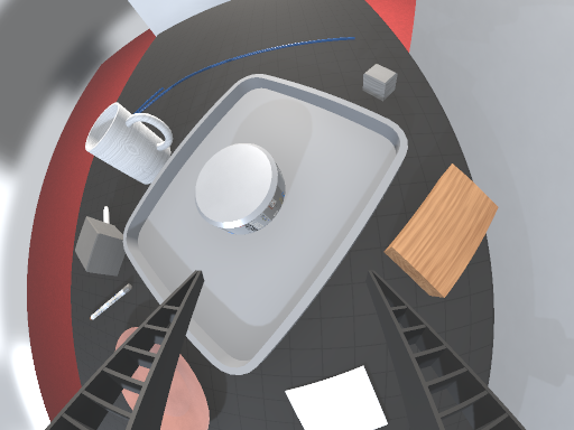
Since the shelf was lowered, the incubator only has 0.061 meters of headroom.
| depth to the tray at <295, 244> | 0.2 meters |
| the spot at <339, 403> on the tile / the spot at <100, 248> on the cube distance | 0.314 meters |
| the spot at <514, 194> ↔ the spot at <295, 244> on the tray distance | 0.507 meters |
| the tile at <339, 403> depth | 0.148 meters |
